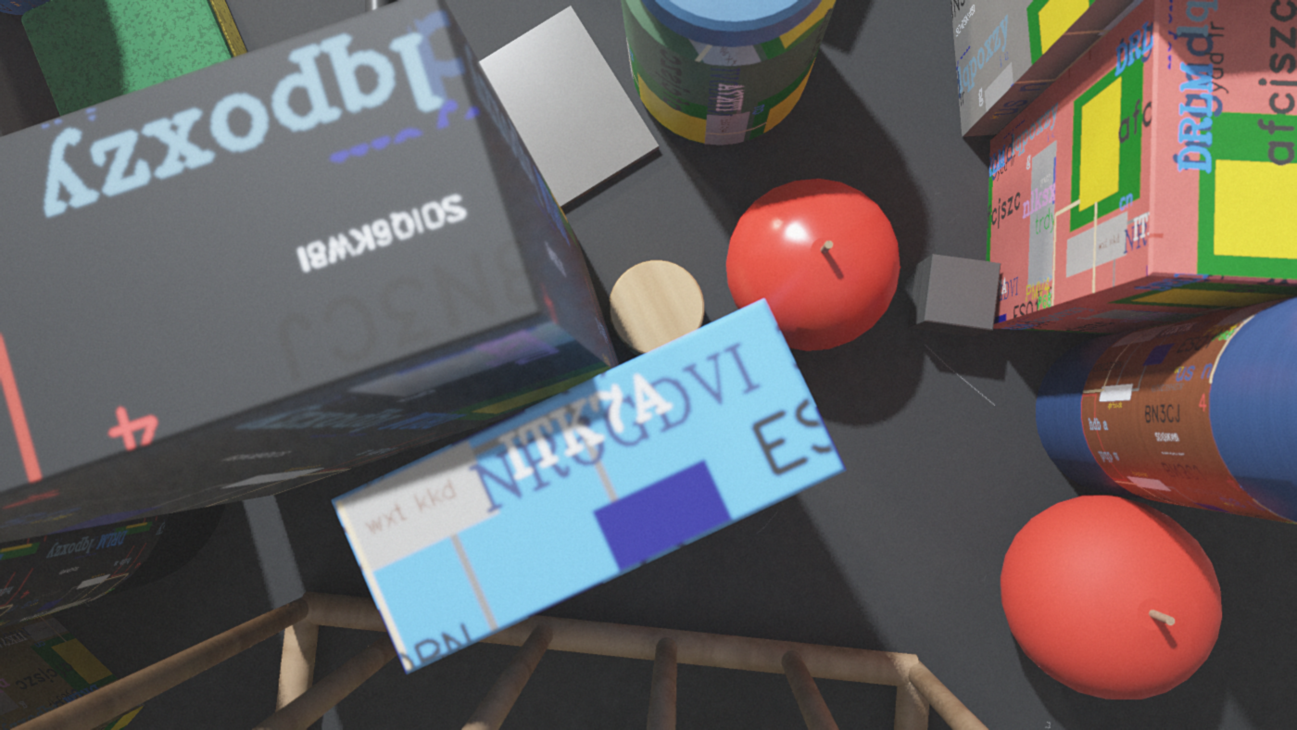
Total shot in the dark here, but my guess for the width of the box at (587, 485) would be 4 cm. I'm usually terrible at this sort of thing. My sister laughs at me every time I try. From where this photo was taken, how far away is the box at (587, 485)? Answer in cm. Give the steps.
True size ≈ 3.4 cm
Endpoints: (546, 400), (626, 572)
Size in the image = sqrt((626 - 546)^2 + (572 - 400)^2) = 190 px
Focal length ≈ 910 px
Distance from the camera = focal length * true size / size in the image = 910 * 3.4 / 190 = 16.3 cm
